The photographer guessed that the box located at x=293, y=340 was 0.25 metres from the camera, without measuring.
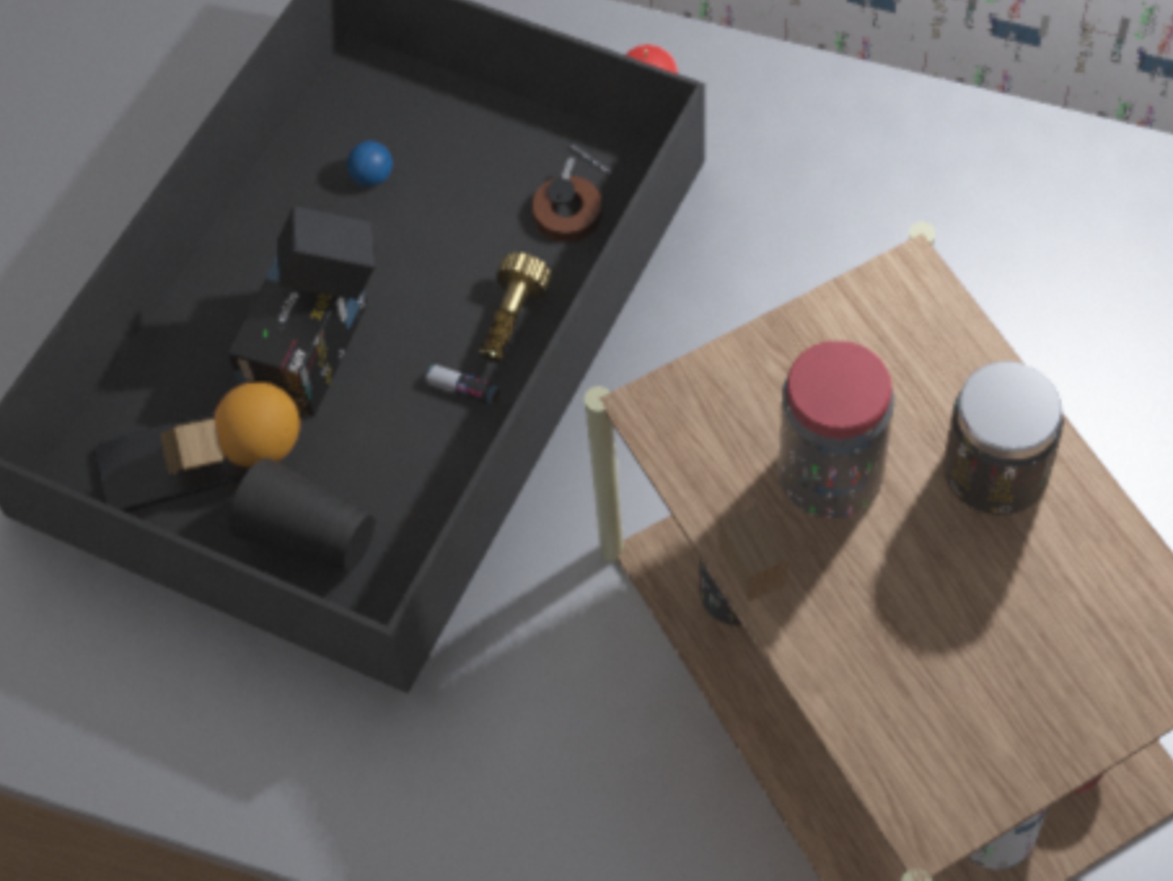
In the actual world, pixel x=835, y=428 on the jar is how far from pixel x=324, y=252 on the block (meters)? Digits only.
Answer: 0.57
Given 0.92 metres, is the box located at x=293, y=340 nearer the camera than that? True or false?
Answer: false
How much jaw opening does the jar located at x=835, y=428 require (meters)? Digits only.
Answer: 0.08
